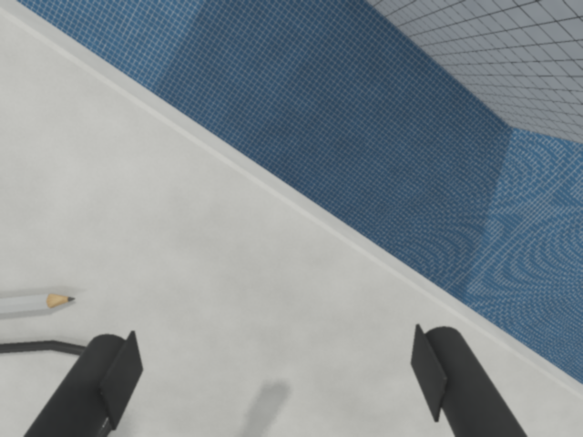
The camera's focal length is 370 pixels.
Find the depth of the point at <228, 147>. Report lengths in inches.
7.7
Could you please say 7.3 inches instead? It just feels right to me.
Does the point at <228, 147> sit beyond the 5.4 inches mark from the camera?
yes
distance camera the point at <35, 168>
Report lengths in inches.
6.9
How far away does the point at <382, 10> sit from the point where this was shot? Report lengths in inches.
37.2
